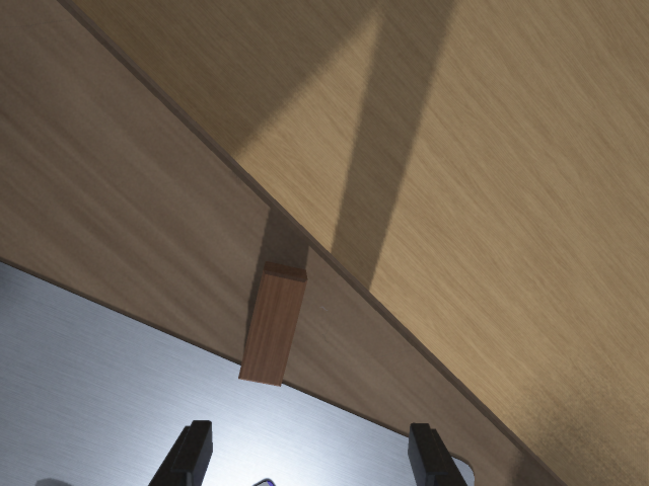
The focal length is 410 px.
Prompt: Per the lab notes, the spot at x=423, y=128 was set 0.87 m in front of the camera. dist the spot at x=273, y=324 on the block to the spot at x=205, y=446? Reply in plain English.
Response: 0.053 m

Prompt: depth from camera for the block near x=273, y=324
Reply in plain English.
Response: The depth is 0.171 m.

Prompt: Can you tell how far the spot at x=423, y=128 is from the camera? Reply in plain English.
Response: Depth: 0.87 m.

